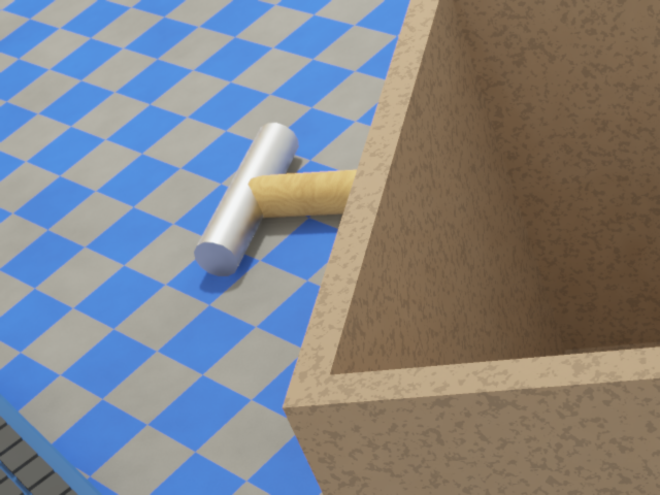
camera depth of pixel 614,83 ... 72.8cm
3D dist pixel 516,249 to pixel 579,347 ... 8.8cm
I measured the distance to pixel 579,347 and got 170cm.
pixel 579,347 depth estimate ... 170cm
